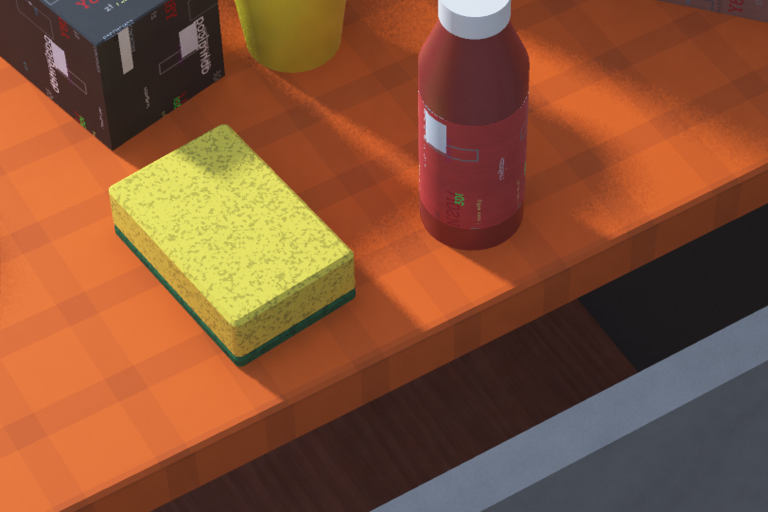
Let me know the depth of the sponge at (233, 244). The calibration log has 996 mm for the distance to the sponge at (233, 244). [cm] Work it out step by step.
Distance from the camera = 99.6 cm (from the question)
Answer: 99.6 cm
